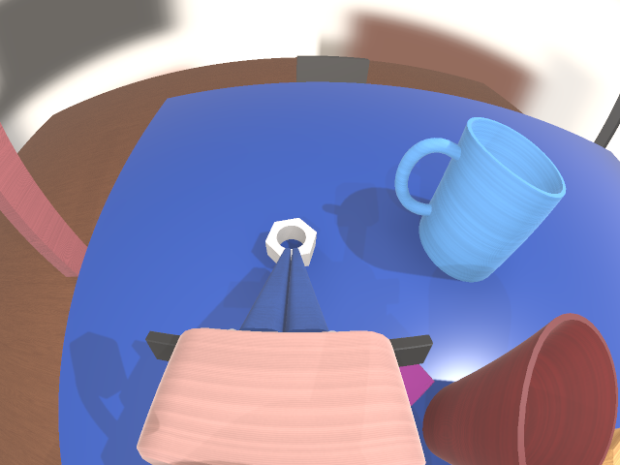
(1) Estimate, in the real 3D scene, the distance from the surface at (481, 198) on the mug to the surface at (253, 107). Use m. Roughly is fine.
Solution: About 0.33m
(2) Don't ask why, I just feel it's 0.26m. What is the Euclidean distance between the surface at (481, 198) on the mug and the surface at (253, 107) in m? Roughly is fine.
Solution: About 0.33m
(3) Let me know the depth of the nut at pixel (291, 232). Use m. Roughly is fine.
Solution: About 0.19m
